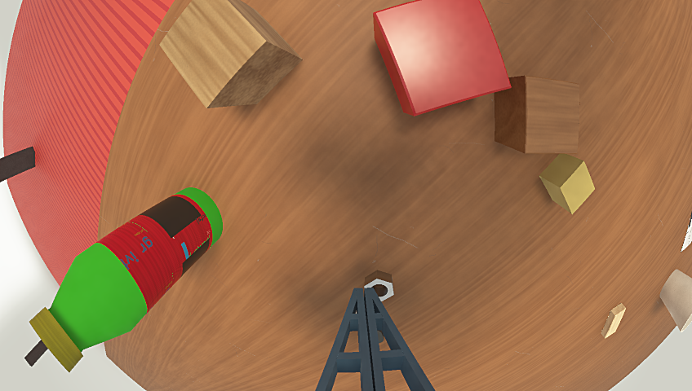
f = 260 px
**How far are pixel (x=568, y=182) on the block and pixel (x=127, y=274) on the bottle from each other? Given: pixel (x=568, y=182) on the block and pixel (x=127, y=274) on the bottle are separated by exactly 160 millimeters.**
160 millimeters

